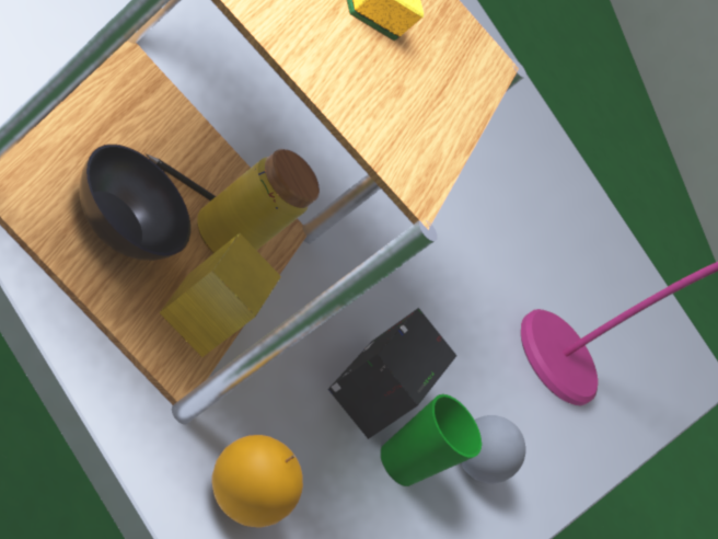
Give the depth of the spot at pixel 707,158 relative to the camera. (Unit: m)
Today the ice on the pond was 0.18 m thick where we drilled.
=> about 5.08 m
